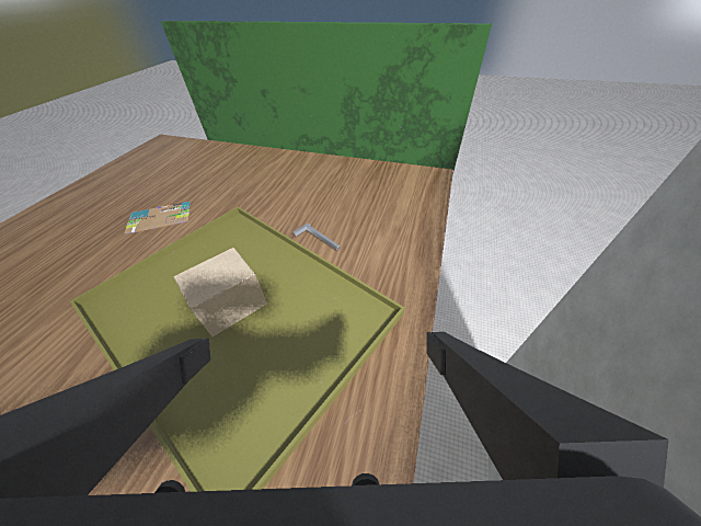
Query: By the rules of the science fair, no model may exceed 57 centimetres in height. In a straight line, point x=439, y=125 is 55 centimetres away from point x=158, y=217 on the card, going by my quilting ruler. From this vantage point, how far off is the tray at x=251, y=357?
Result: 26.9 centimetres
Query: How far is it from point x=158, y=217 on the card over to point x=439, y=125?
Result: 55 centimetres
